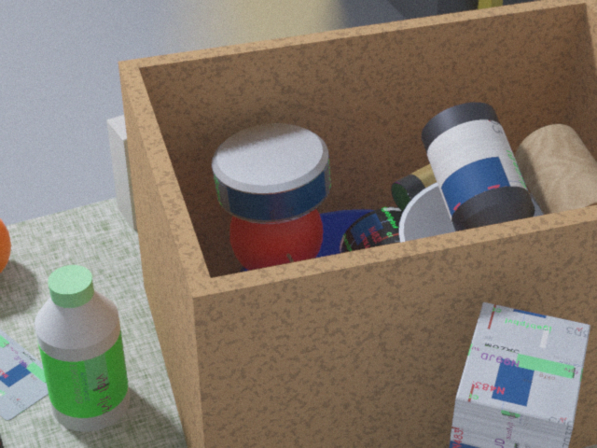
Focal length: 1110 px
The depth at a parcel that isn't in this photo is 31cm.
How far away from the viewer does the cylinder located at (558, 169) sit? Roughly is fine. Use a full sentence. The cylinder located at (558, 169) sits 74cm from the camera.
